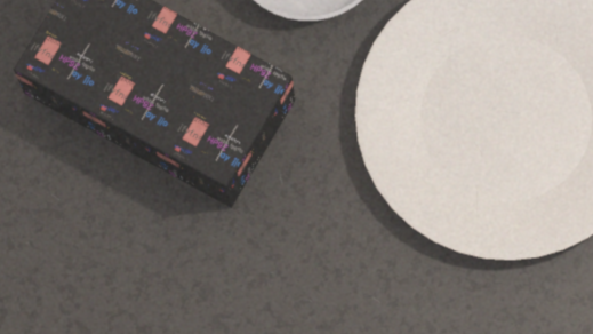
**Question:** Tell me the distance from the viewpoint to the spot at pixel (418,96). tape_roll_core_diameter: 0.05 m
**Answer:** Approximately 2.34 m.

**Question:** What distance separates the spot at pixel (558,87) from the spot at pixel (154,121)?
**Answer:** Around 0.3 m, point to point.

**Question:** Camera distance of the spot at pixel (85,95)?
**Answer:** 2.29 m.

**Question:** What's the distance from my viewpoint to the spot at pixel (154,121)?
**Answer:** The camera is 2.28 m from the spot at pixel (154,121).

